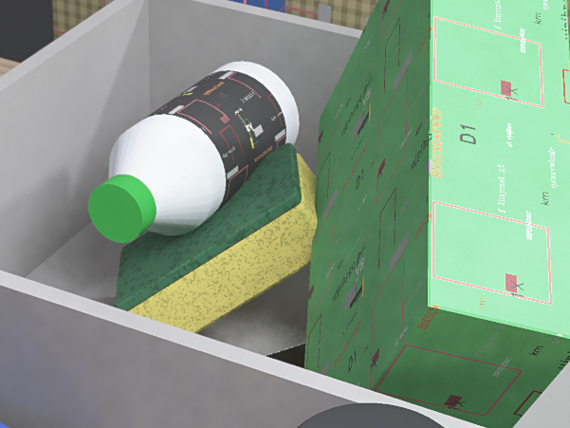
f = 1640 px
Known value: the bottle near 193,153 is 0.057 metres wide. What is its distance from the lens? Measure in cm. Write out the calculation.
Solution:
True size = 5.7 cm (given)
Edge pixels: (156, 110), (225, 203)
Size in the image = √((225 - 156)² + (203 - 110)²) = 116 px
Distance from the camera = focal length · true size / size in the image = 1640 · 5.7 / 116 = 80.6 cm
